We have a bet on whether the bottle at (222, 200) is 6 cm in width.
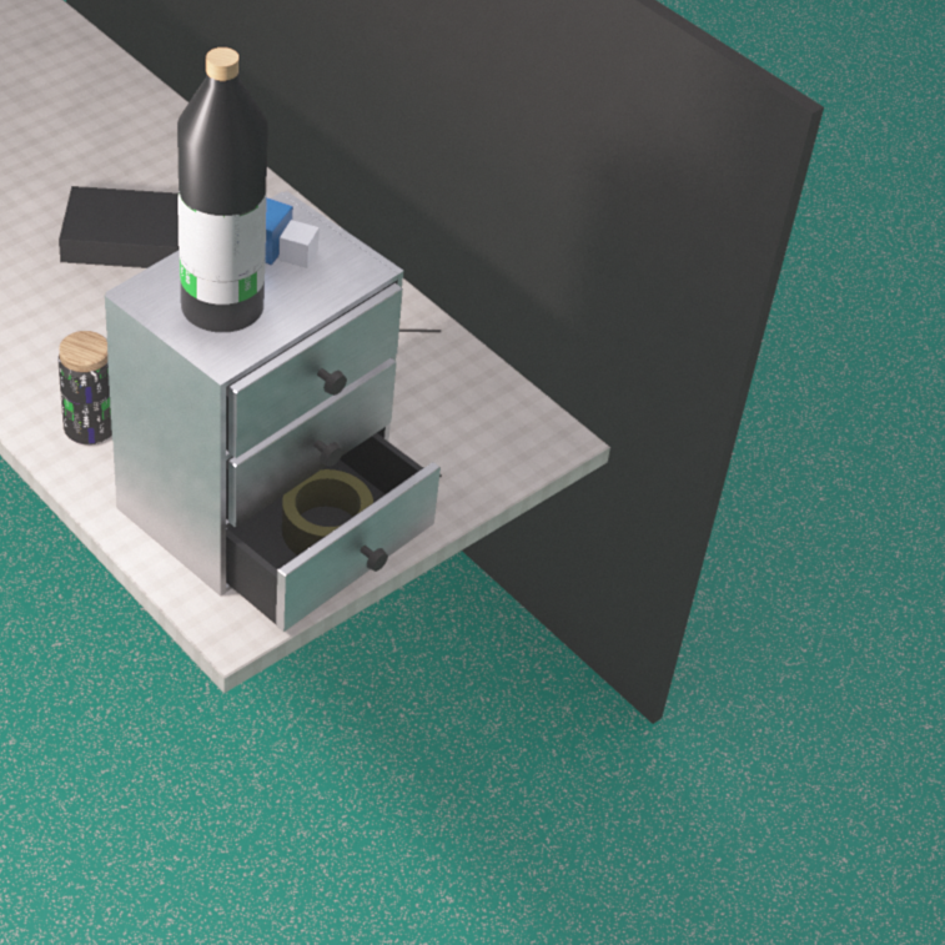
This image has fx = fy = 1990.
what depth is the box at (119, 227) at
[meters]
2.64 metres.
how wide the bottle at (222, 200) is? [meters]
0.09 metres.
